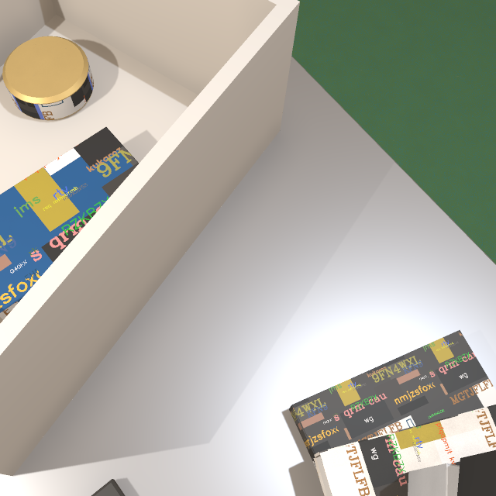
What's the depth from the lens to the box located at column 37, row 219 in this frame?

20.5 in

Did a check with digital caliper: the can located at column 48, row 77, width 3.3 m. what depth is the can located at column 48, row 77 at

23.2 in

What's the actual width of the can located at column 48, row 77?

That 3.3 m doesn't fit this picture. I'd estimate 3.3 in.

